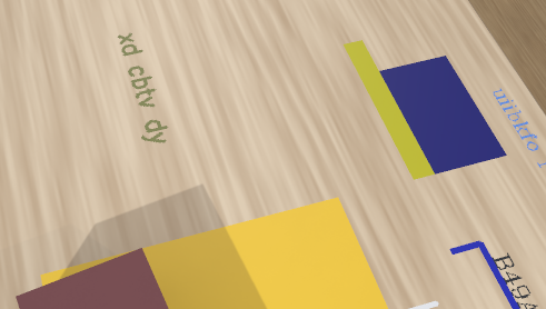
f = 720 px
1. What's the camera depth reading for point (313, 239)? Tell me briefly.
277 millimetres.
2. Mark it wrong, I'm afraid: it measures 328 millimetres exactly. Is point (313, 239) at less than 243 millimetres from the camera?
No.
